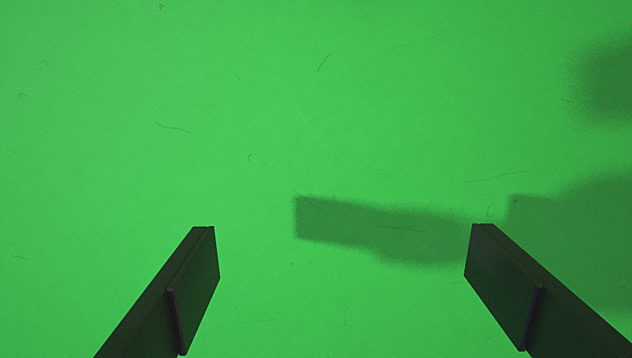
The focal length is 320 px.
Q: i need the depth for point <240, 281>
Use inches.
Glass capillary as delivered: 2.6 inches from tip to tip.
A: 6.7 inches
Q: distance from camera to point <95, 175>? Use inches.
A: 5.9 inches
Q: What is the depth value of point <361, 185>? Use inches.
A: 6 inches
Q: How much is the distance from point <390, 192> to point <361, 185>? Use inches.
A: 0.6 inches
